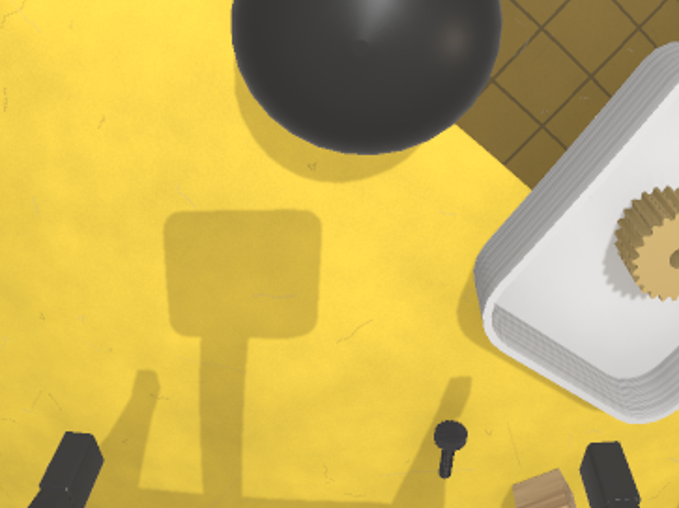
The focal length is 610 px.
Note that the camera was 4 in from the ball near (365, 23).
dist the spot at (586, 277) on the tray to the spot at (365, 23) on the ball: 5 in
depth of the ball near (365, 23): 4 in
